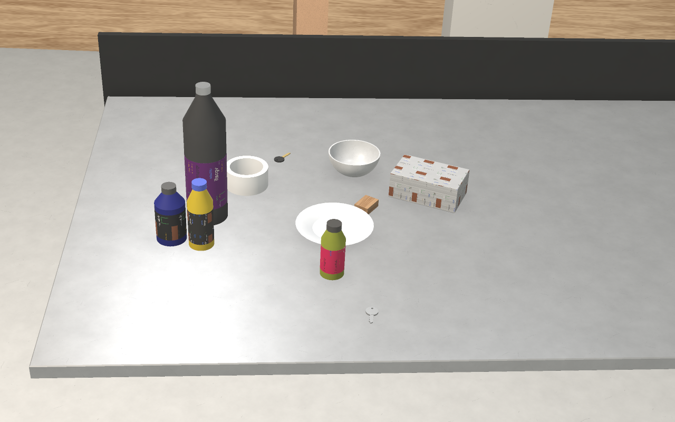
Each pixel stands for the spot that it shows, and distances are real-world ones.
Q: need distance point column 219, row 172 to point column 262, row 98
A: about 62 centimetres
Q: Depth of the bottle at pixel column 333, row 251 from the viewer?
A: about 191 centimetres
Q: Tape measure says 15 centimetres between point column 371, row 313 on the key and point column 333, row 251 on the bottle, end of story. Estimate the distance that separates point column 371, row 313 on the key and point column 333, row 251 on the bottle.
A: 15 centimetres
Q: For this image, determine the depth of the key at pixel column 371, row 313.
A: about 192 centimetres
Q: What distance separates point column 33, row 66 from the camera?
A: about 465 centimetres
